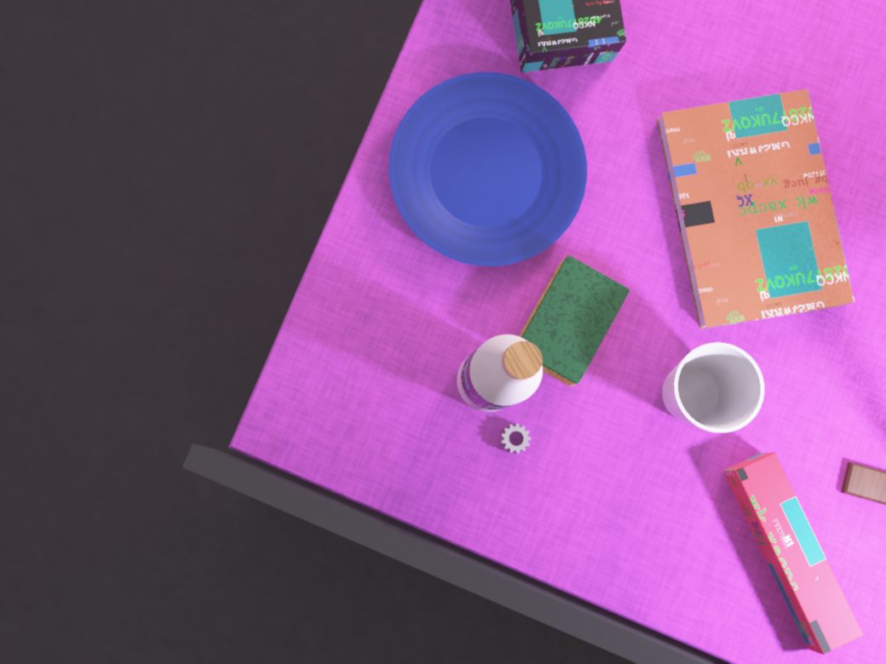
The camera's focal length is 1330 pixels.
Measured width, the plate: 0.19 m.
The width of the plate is 0.19 m.
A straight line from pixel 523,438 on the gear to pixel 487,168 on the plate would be 0.26 m long.
